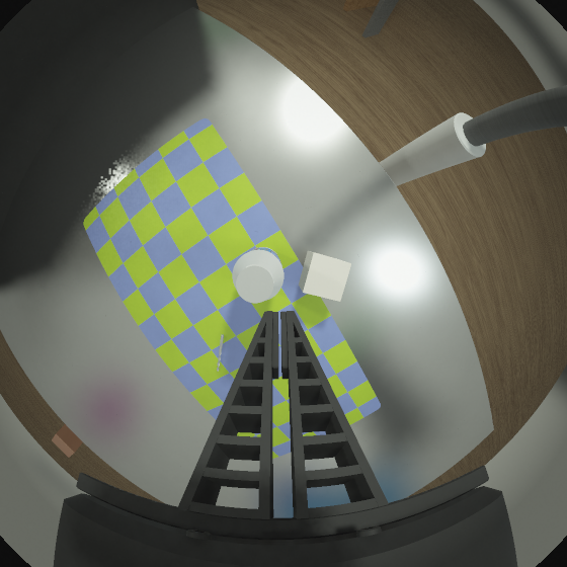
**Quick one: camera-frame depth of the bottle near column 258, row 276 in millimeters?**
approx. 184 millimetres

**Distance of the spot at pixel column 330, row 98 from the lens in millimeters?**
approx. 1044 millimetres

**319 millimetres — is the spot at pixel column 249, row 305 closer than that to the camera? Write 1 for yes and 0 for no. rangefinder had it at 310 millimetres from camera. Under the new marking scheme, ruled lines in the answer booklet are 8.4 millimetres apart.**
1

